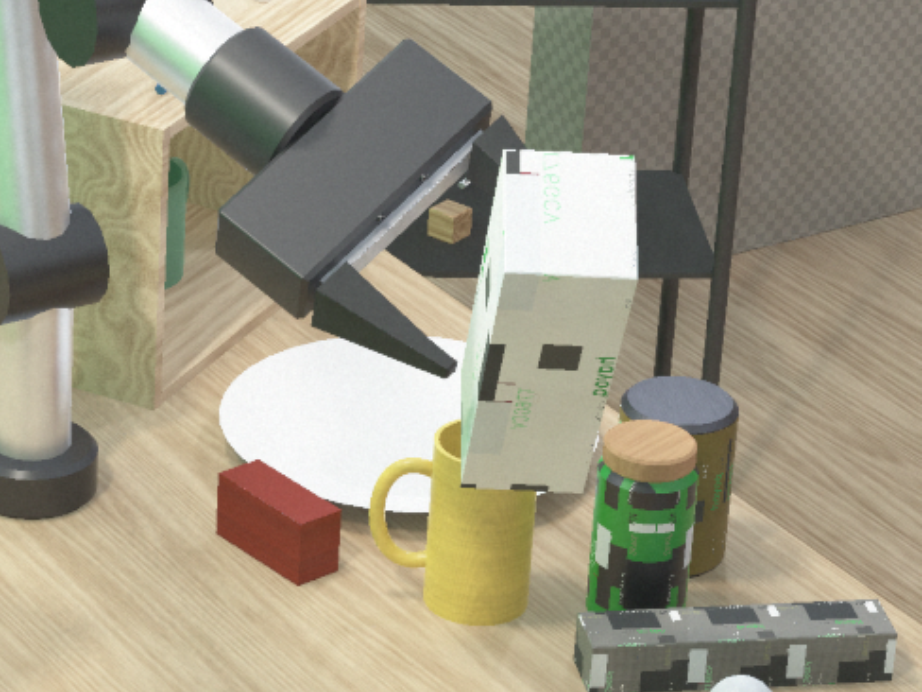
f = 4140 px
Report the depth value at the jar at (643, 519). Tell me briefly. The scene depth at the jar at (643, 519) is 2.49 m.
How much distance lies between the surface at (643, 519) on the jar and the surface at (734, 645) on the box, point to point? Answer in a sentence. A straight line from the surface at (643, 519) on the jar to the surface at (734, 645) on the box would be 0.09 m long.
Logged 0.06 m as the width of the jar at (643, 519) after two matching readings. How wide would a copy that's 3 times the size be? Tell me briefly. It works out to 0.18 m.
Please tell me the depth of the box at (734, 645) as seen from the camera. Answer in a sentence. The range from the camera to the box at (734, 645) is 2.45 m.
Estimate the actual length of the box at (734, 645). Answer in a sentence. The true length of the box at (734, 645), not its pixel size, is 0.19 m.
